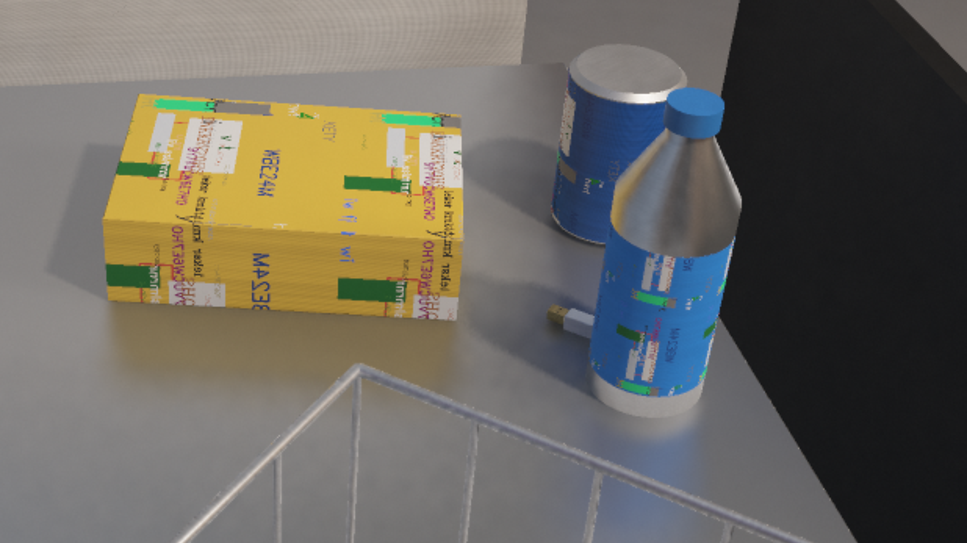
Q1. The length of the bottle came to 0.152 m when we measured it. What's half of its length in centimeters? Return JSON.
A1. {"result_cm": 7.6}

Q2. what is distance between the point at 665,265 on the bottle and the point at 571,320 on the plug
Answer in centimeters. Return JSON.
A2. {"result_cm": 10.3}

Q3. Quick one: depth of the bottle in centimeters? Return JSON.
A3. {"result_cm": 71.7}

